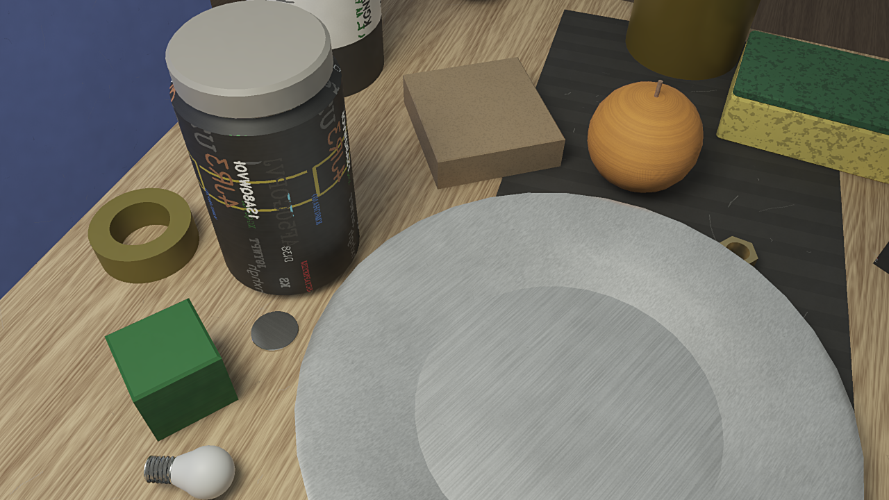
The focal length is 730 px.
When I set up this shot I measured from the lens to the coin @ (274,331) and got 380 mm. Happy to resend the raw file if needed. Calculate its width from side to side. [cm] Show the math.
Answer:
Depth = 38.0 cm (your figure)
Edges: (251, 331), (298, 331)
Size in pixels = 298 - 251 = 47 px
Real size = depth * size in pixels / focal length = 38.0 * 47 / 730 = 2.4 cm
